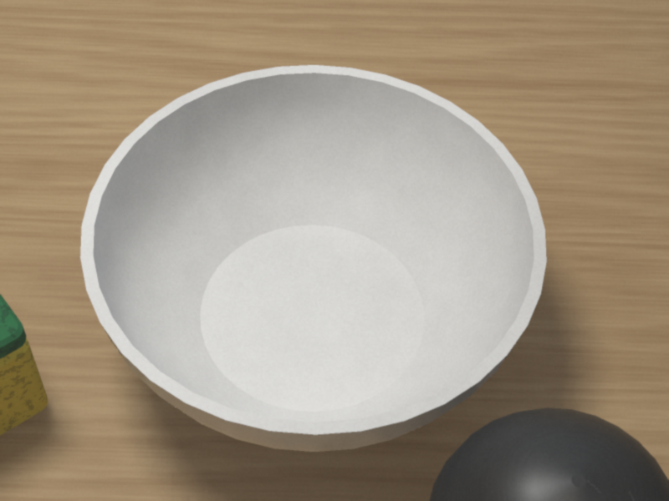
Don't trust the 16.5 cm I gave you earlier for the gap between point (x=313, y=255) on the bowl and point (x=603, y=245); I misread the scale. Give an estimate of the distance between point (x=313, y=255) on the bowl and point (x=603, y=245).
Approximately 8.5 cm
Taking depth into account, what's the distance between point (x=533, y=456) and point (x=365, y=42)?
Approximately 18.9 cm
